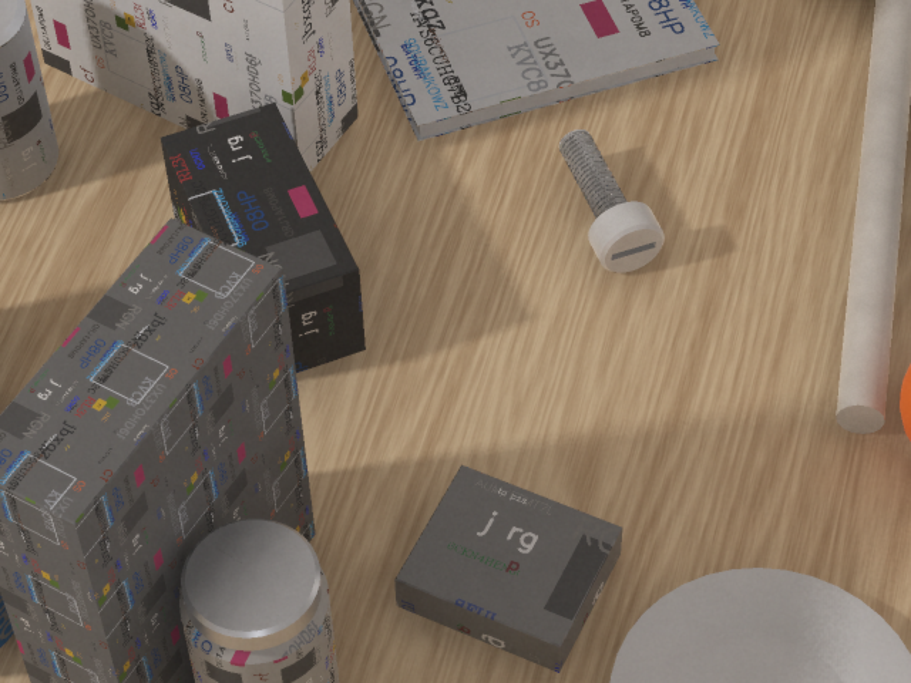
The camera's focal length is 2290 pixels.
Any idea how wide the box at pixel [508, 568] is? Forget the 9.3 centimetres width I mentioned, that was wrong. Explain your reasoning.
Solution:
Distance ~ 112.2 cm
Endpoints: (422, 531), (595, 602)
Size in the image = sqrt((595 - 422)**2 + (602 - 531)**2) = 187 px
True size = distance * size in the image / focal length = 112.2 * 187 / 2290 = 9.2 cm
